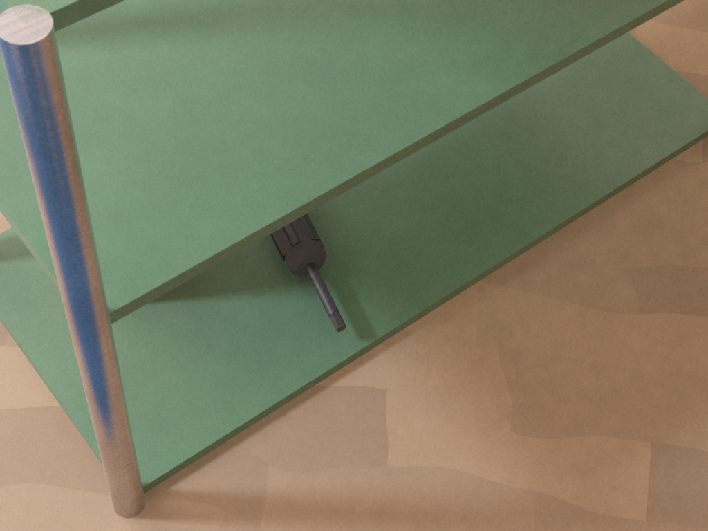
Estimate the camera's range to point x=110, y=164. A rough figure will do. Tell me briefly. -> The distance from the camera to point x=110, y=164 is 55 centimetres.
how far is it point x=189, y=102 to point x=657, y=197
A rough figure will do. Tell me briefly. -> Going straight from point x=189, y=102 to point x=657, y=197 covers 34 centimetres.
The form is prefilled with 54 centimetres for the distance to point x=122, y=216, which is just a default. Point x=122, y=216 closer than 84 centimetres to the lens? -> Yes
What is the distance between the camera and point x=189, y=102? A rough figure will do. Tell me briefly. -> In camera coordinates, point x=189, y=102 has a depth of 57 centimetres.
